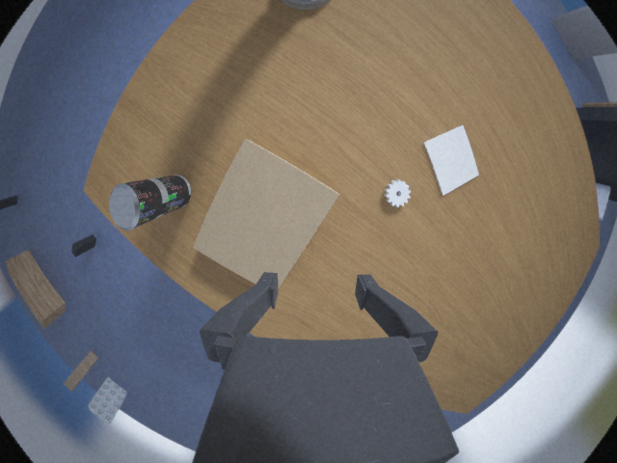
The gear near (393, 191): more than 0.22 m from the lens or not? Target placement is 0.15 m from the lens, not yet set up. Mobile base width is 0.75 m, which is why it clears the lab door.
yes

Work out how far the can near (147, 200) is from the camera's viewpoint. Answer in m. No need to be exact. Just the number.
0.2

